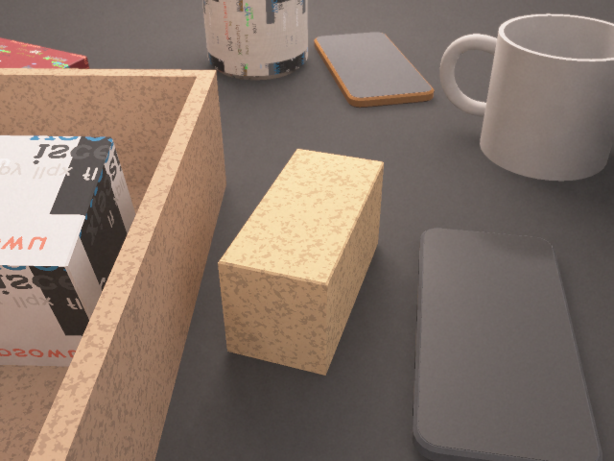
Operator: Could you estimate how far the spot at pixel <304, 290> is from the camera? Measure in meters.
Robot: 0.256 m
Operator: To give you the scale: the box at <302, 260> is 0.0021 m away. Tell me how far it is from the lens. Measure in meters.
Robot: 0.0021 m can't be right. It looks like about 0.263 m.
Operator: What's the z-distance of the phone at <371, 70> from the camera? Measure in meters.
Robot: 0.536 m
